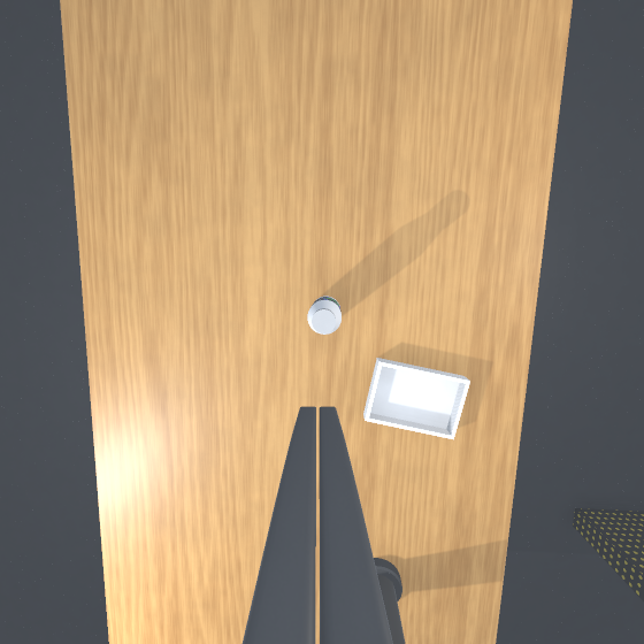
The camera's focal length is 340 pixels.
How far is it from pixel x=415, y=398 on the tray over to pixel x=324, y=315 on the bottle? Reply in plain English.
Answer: Straight line: 23.7 centimeters.
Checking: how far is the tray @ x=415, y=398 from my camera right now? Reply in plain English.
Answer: 55.2 centimeters, roughly.
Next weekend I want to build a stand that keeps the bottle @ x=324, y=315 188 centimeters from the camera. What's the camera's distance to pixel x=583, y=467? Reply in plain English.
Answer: I'd say 153.5 centimeters.
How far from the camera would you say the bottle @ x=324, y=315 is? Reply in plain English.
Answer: I'd estimate 42 centimeters.
